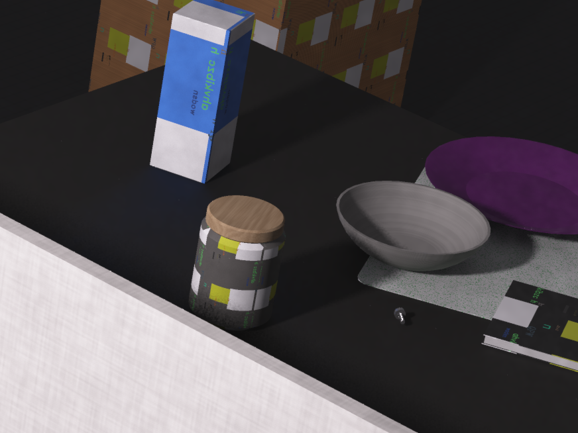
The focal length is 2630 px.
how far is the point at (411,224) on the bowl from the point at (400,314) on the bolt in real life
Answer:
0.21 m
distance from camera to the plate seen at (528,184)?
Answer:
3.11 m
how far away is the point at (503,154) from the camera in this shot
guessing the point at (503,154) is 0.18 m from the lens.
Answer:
3.15 m
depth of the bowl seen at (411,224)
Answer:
2.95 m
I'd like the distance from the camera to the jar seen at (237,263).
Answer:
2.65 m
